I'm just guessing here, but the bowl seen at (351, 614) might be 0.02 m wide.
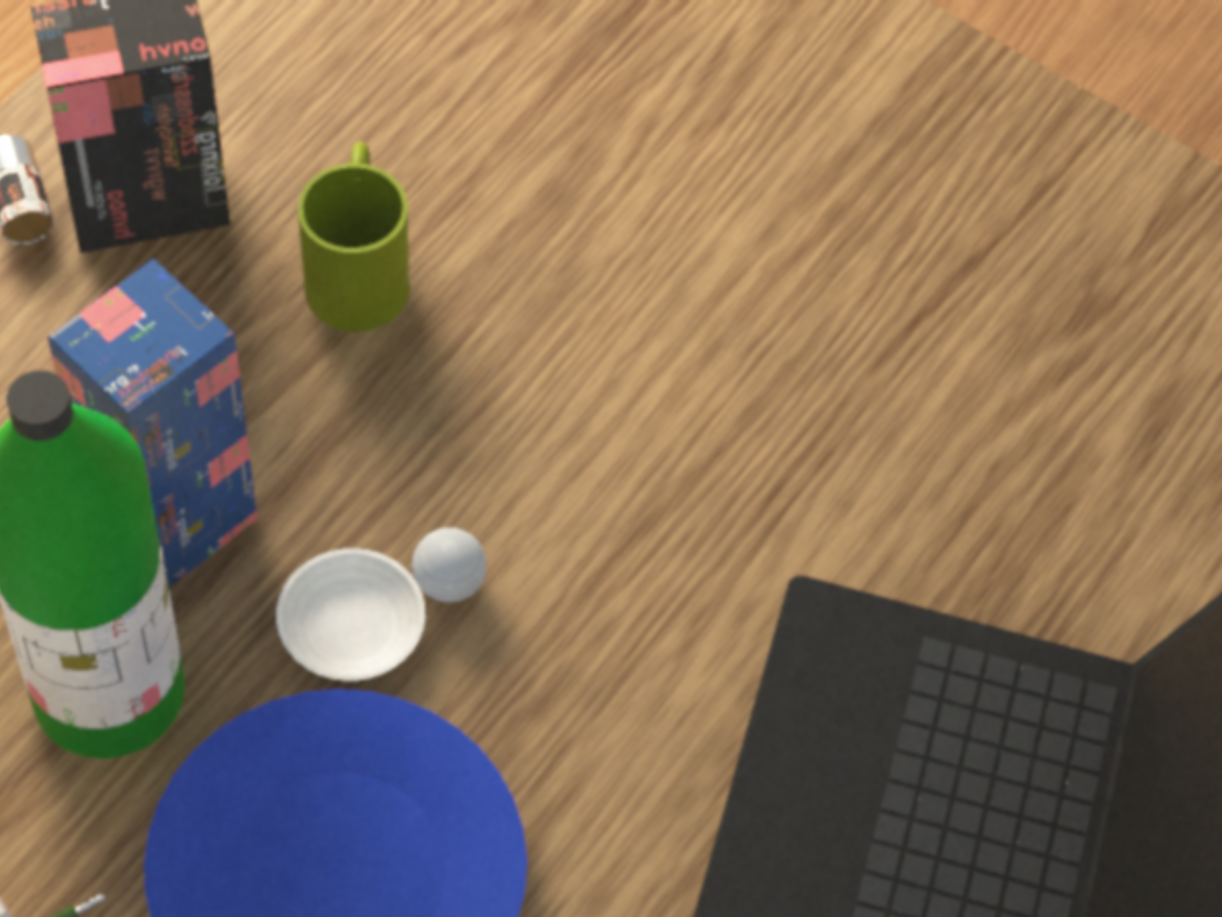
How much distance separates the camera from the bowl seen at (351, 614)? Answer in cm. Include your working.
Physical size: about 8.3 cm
Endpoints: (277, 614), (423, 614)
Apparent size = 423 - 277 = 146 px
Focal length: about 2790 px
Distance = focal length * physical size / apparent size = 2790 * 8.3 / 146 = 158.6 cm
